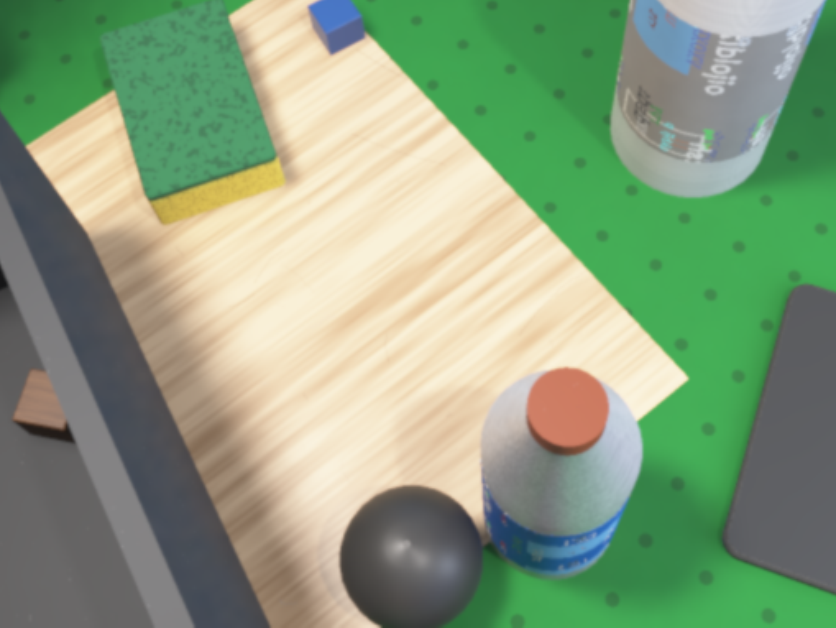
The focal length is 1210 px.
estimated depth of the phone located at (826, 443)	0.601 m.
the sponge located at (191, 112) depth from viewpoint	0.663 m.
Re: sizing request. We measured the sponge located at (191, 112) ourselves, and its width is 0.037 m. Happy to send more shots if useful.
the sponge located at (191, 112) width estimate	0.037 m.
